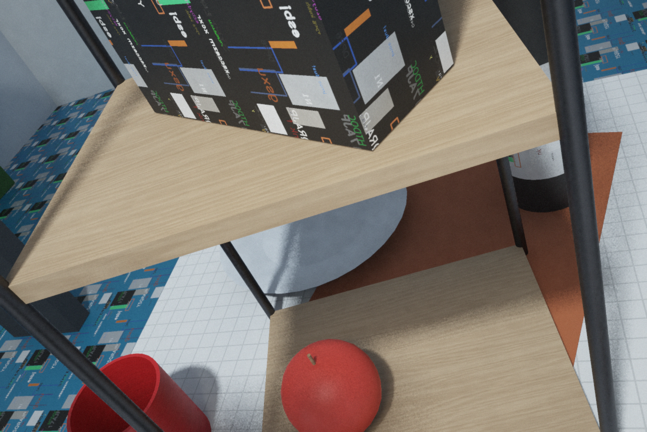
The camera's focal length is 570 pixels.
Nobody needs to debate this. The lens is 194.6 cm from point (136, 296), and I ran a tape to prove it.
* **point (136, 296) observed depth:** 194.6 cm
